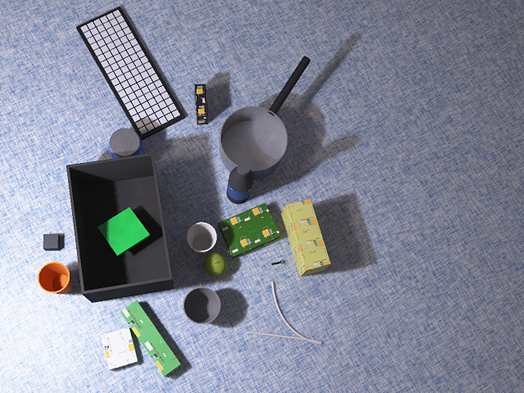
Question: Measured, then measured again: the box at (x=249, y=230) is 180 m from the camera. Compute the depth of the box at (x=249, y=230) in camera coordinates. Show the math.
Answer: 180 m can't be right, so I'll go by the picture.
Actual span: about 13.3 cm
Opposite edges: (224, 241), (273, 219)
Apparent span = sqrt((273 - 224)^2 + (241 - 219)^2) = 54 px
Focal length: about 740 px
Depth = focal length * actual span / apparent span = 740 * 13.3 / 54 = 182.3 cm
